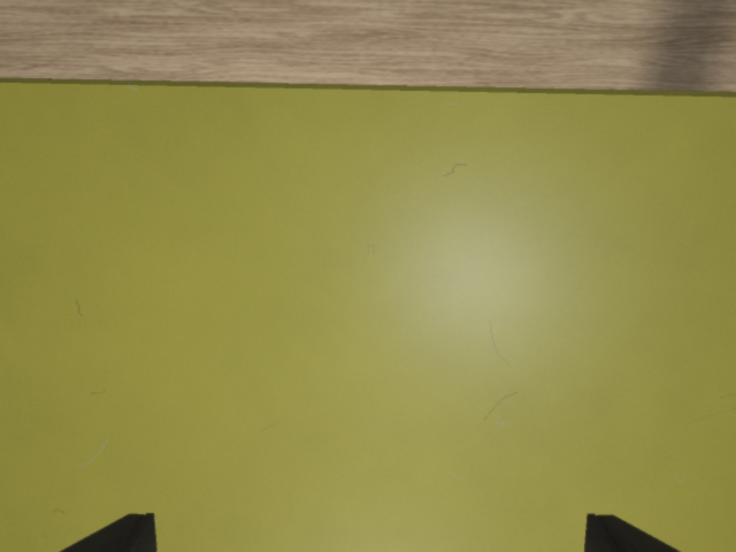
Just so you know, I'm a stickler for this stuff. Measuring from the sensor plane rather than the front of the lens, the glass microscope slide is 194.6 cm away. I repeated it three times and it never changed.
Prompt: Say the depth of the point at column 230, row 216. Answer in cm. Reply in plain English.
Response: Approximately 18.5 cm.

